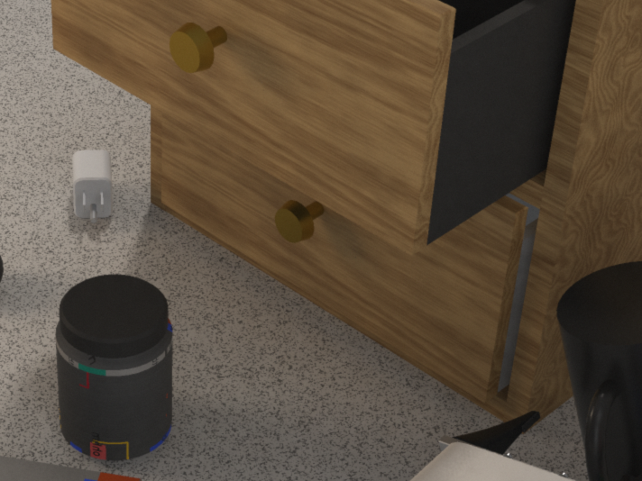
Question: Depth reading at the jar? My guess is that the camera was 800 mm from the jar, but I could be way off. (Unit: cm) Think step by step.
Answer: Real size ≈ 11.3 cm
Endpoints: (114, 274), (114, 459)
Apparent size = 459 − 274 = 185 px
Focal length ≈ 1730 px
Depth = focal length × real size ÷ apparent size = 1730 × 11.3 ÷ 185 = 105.7 cm
